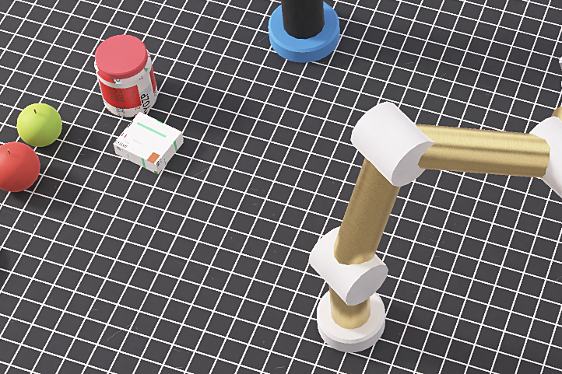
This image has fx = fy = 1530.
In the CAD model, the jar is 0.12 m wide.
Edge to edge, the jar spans 0.12 m.
